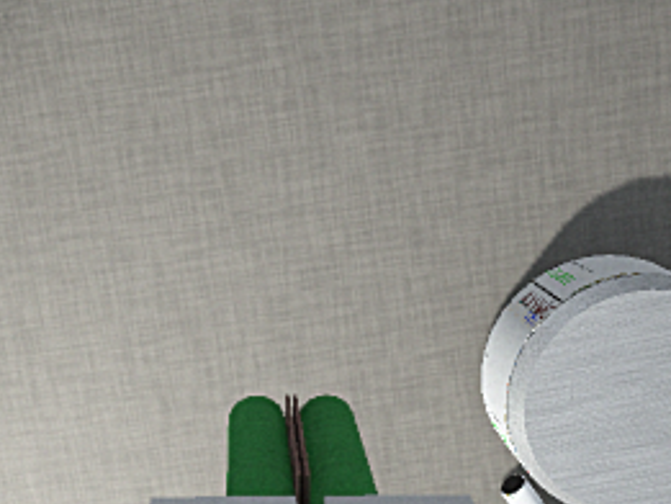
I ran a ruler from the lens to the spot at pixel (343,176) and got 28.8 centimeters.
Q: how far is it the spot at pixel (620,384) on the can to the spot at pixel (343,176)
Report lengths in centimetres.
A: In the real scene, the spot at pixel (620,384) on the can and the spot at pixel (343,176) are separated by 11.3 centimeters, point to point.
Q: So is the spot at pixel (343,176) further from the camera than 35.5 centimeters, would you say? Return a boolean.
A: False
